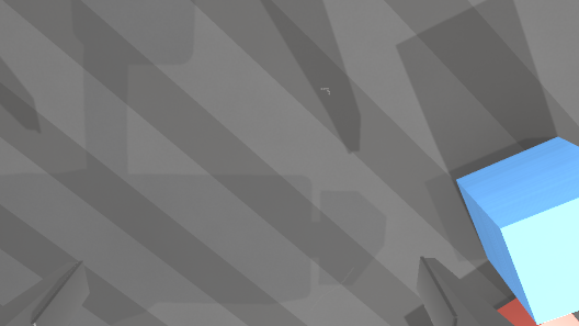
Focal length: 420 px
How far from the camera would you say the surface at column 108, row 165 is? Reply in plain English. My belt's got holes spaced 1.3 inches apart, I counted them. Roughly 6.4 inches.
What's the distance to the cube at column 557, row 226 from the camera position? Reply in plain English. The depth is 4.8 inches.
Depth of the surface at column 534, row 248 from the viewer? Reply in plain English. Approximately 4.9 inches.
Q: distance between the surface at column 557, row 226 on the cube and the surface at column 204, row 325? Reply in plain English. About 5.6 inches apart.
